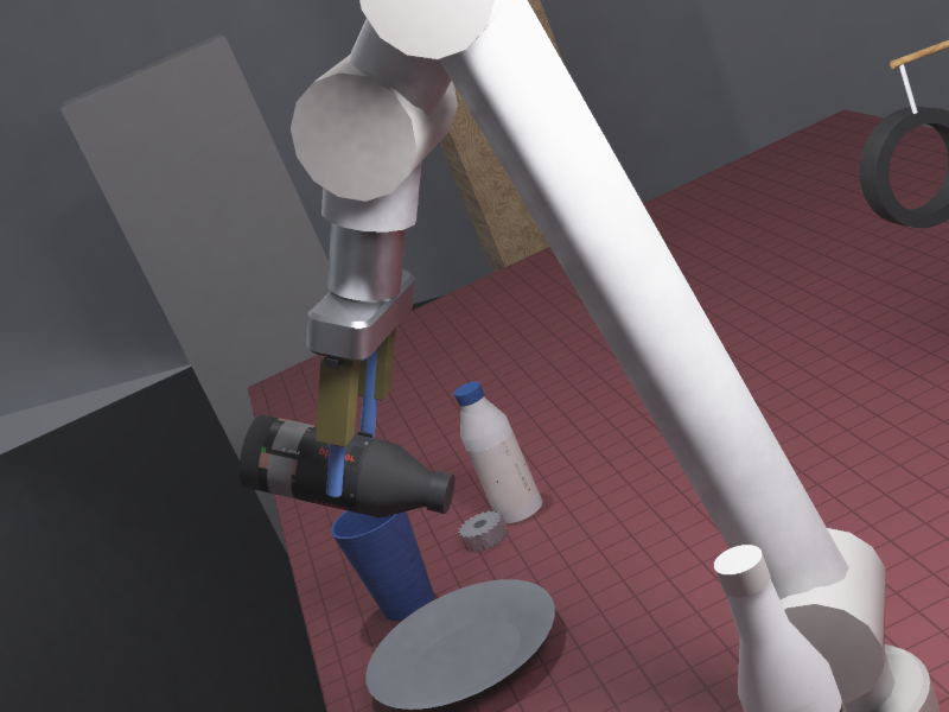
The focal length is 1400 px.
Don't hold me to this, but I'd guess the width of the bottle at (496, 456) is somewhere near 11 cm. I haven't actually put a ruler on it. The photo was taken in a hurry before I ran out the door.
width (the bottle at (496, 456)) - 5 cm.
